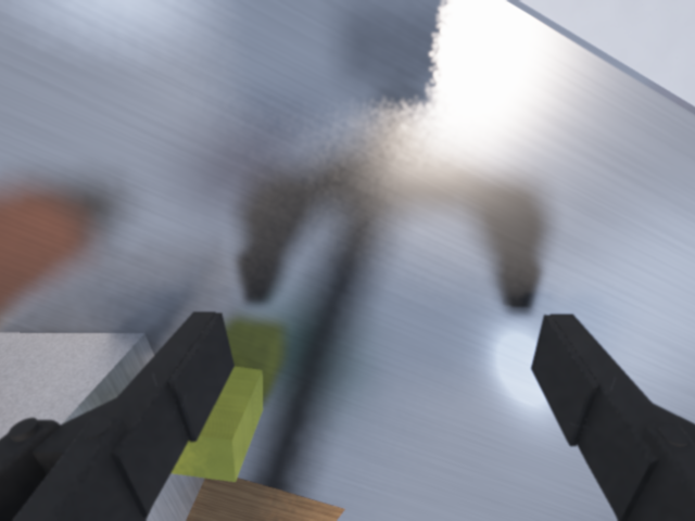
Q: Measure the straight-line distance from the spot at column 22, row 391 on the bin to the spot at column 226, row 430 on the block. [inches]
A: about 2.6in
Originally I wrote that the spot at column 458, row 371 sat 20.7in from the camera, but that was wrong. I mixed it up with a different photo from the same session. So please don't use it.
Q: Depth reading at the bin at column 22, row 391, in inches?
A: about 5.1in
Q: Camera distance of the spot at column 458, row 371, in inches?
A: about 5.6in
